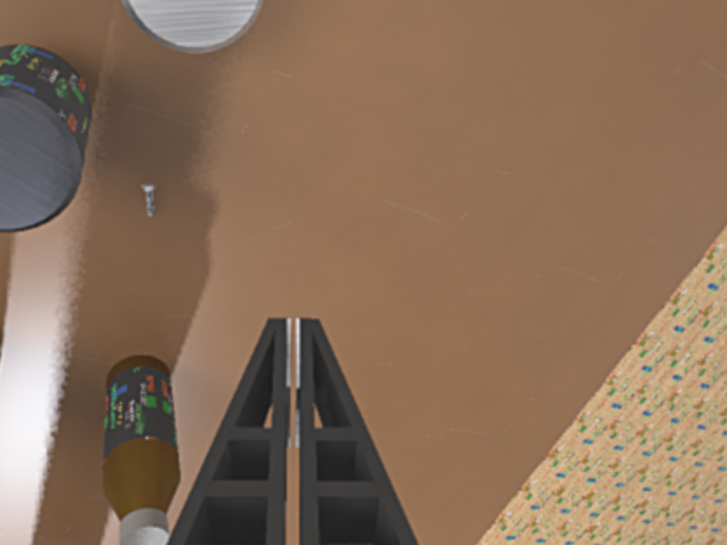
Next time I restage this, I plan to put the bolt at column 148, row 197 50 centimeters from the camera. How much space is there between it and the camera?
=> Approximately 38.6 centimeters
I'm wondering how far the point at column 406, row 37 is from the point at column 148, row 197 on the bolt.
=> Approximately 21.3 centimeters
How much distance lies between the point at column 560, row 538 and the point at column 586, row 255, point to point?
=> Approximately 238.6 centimeters
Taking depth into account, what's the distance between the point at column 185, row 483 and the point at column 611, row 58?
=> Approximately 52.6 centimeters
